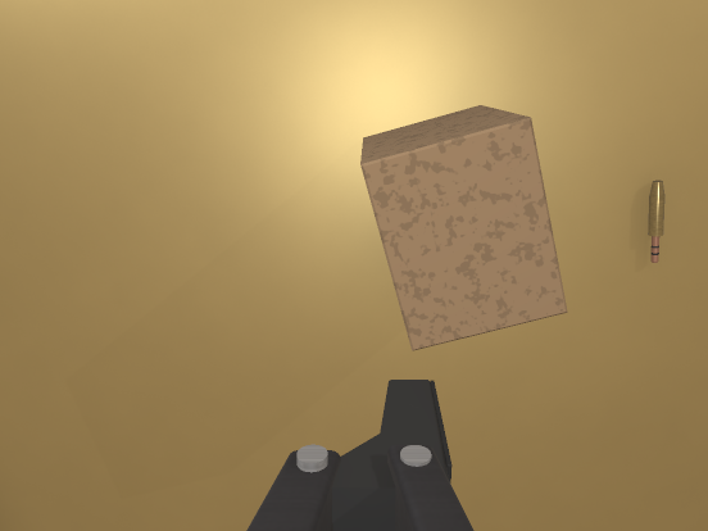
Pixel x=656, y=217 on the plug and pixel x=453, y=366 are 12 cm apart.
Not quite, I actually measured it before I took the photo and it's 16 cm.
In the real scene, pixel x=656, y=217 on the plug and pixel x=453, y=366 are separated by 16 cm, point to point.
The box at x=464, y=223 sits 26 cm from the camera.
